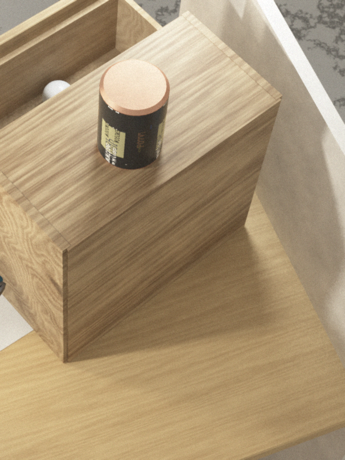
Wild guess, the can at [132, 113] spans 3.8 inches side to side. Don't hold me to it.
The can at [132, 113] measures 2.8 inches across.
